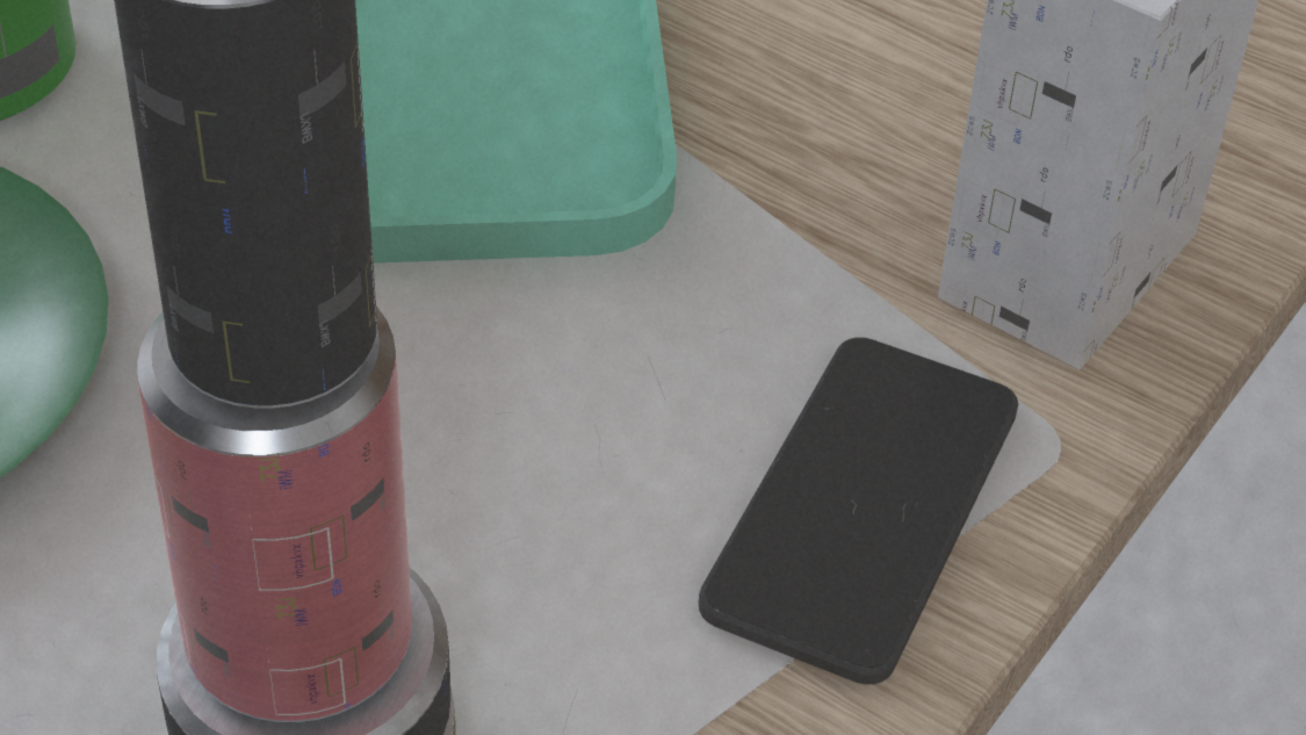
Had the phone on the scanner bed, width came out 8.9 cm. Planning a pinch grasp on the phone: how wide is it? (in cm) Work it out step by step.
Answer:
Actual size = 8.9 cm (given)
Answer: 8.9 cm
